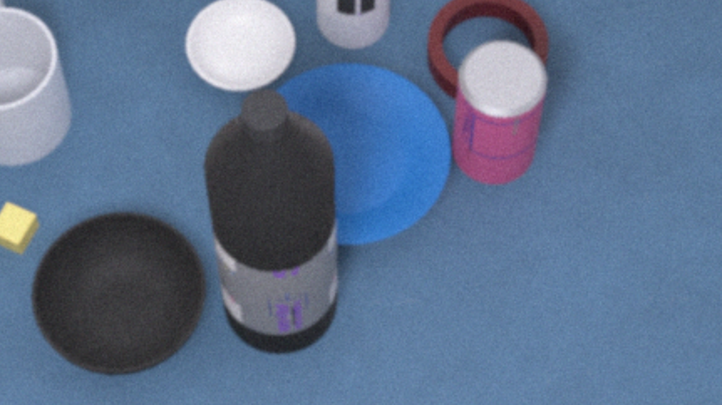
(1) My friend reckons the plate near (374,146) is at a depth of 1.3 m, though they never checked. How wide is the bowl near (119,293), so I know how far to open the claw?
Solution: 0.13 m
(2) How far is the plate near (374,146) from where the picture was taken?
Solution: 1.6 m
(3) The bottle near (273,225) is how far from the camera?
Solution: 1.32 m
